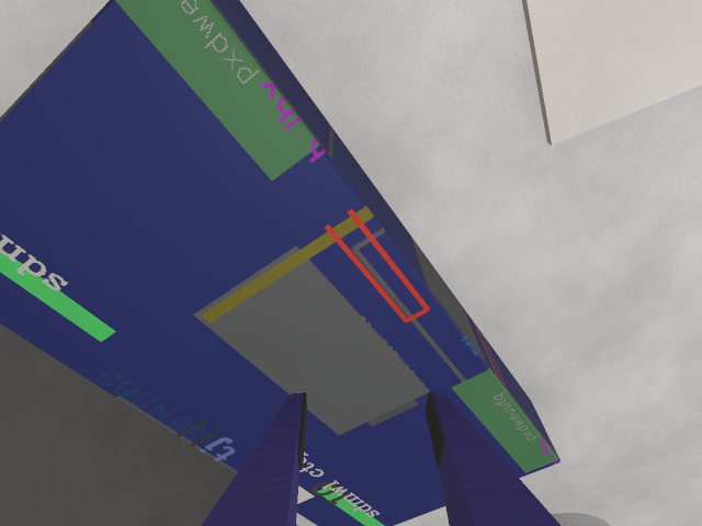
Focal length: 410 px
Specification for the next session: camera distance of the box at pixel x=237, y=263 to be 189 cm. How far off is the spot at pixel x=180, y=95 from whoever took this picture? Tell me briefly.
Around 10 cm.

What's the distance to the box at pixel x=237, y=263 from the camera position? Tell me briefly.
Roughly 12 cm.

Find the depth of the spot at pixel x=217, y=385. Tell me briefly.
Close to 15 cm.

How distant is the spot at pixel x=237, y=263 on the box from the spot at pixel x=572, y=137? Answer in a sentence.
The distance is about 12 cm.

